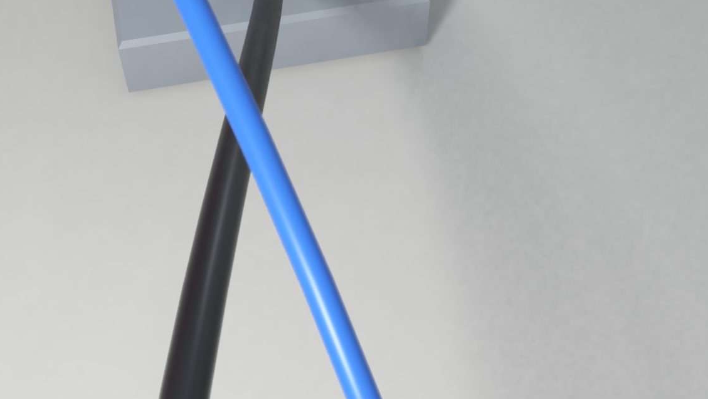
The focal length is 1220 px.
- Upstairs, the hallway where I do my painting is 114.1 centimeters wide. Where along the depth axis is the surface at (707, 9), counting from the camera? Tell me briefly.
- 48.7 centimeters from the camera.
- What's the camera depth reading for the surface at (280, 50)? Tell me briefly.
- That's 45.8 centimeters.
